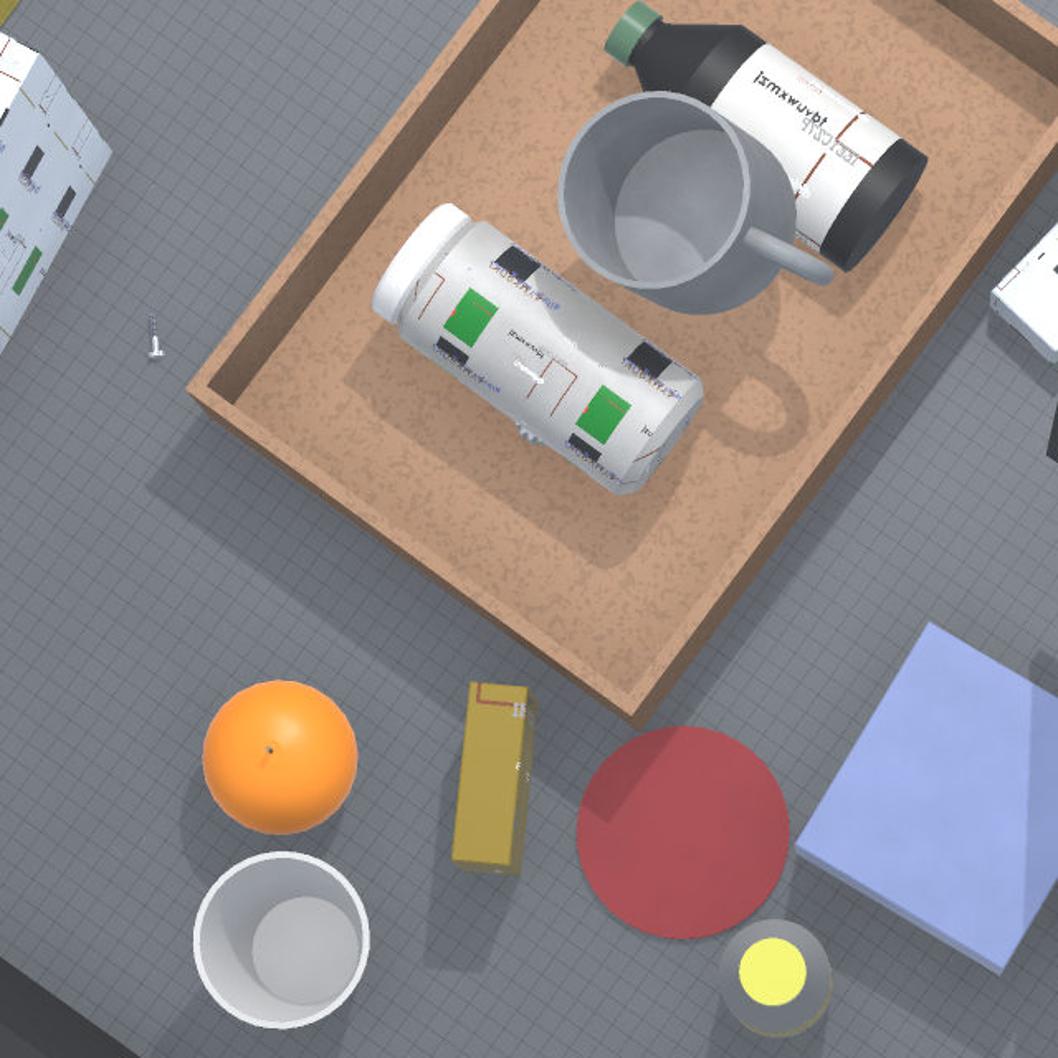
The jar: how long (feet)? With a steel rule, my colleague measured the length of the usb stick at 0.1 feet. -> It's about 0.5 feet long.
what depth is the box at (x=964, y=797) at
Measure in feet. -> Estimated at 7 feet.
